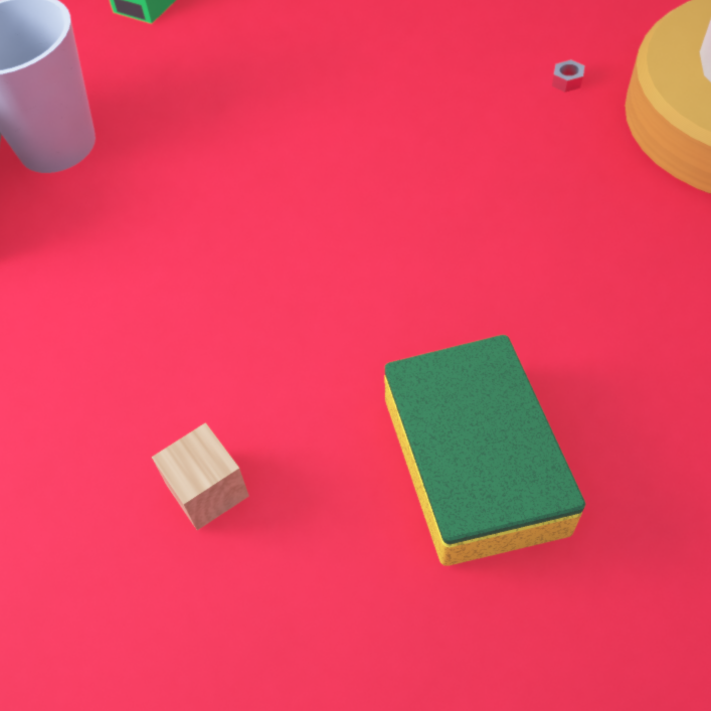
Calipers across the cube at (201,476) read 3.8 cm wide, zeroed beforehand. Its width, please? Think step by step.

Actual span ≈ 3.8 cm (from the question)
So the width is 3.8 cm.
